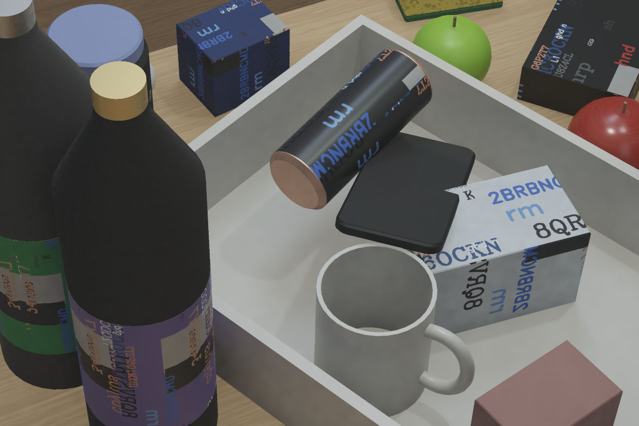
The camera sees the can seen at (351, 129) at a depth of 107 cm.
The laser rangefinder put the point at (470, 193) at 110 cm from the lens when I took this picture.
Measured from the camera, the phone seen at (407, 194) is 109 cm away.
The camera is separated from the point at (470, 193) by 110 cm.
